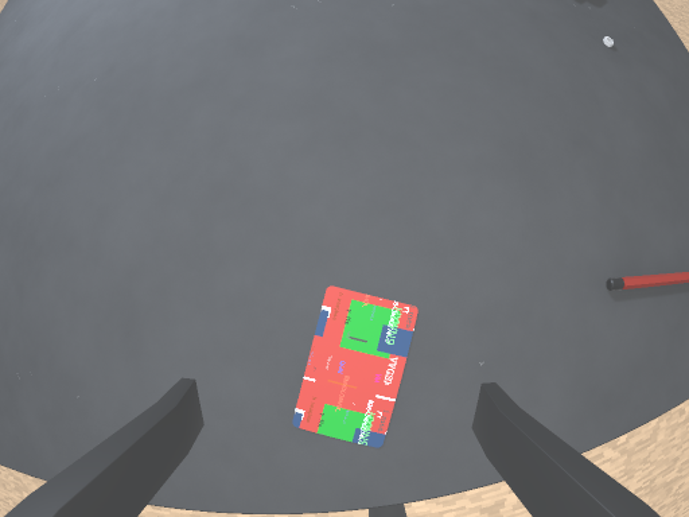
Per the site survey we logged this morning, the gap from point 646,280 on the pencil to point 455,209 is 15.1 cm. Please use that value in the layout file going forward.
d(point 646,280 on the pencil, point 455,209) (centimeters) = 15.1
